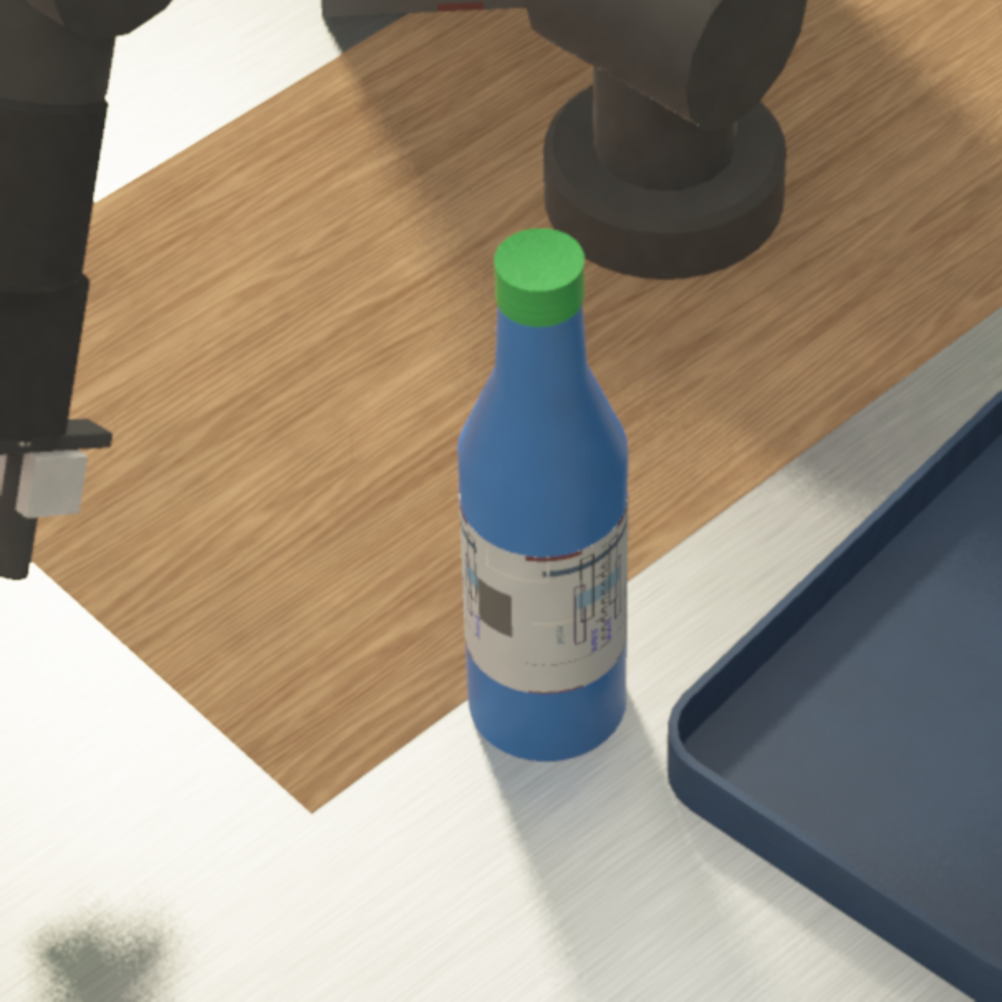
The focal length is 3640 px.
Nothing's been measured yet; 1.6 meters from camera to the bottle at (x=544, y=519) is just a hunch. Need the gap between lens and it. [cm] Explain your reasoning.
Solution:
Real size ≈ 5.8 cm
Opposite edges: (459, 495), (626, 495)
Size in pixels = 626 - 459 = 167 px
Distance from the camera = focal length · real size / size in pixels = 3640 · 5.8 / 167 = 126.4 cm
